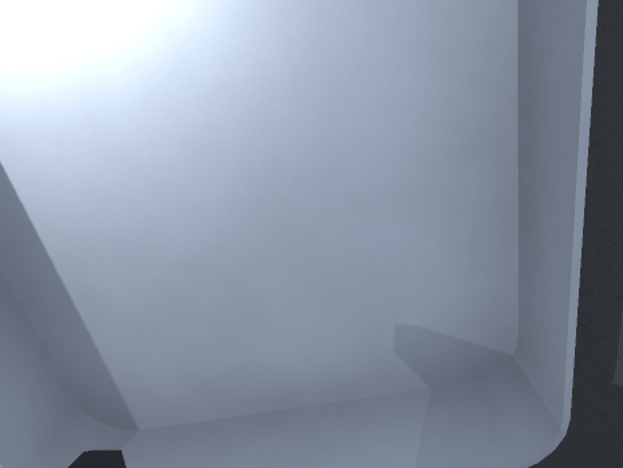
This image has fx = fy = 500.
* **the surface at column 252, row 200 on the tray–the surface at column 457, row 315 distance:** 95 millimetres
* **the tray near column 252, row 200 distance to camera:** 182 millimetres
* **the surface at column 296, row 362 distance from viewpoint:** 216 millimetres
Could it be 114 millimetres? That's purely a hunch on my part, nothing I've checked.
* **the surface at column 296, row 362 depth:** 216 millimetres
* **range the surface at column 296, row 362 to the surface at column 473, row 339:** 76 millimetres
